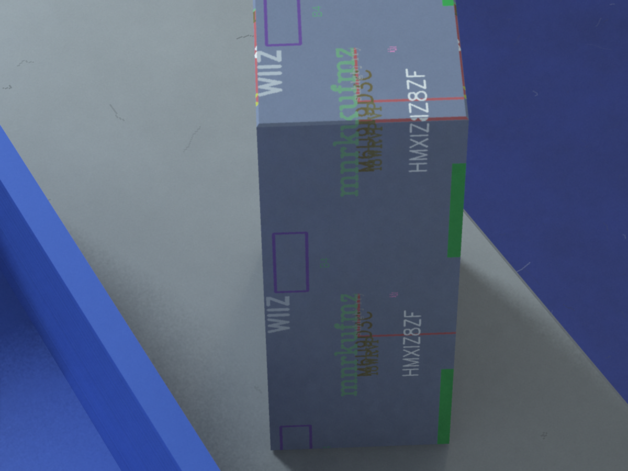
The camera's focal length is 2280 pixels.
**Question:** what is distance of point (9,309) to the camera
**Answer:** 85.4 cm

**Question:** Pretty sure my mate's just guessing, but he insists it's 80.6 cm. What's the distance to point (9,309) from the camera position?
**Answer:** 85.4 cm

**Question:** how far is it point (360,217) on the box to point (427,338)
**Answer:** 6.8 cm

